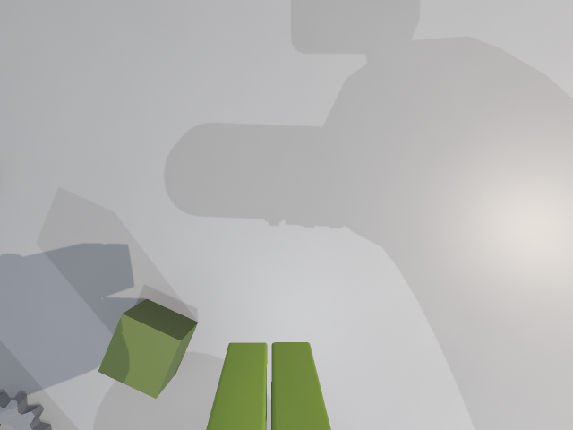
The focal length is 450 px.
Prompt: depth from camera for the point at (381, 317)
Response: about 9 inches

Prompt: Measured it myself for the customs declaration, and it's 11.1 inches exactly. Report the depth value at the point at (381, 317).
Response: 11.1 inches

